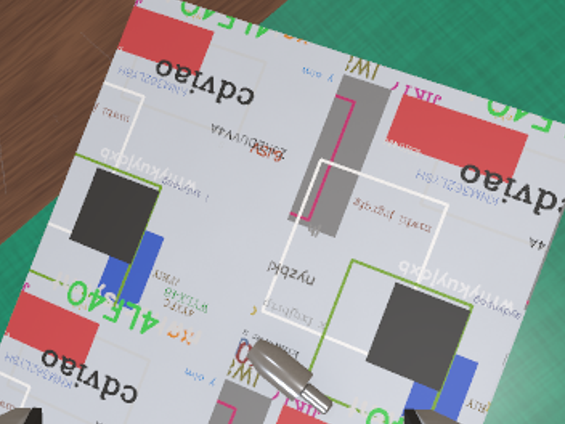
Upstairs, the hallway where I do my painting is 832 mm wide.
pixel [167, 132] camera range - 263 mm.
